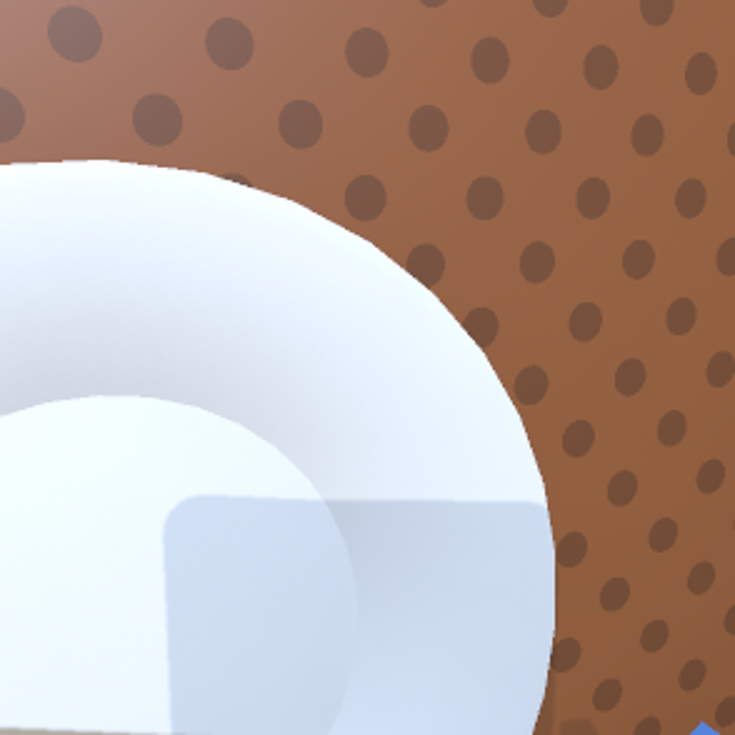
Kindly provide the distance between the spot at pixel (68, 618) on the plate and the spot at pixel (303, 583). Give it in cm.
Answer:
4.3 cm
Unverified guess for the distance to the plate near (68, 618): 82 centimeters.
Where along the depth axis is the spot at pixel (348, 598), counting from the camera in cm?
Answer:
17.1 cm
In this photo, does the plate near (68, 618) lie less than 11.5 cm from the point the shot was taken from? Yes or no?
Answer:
No
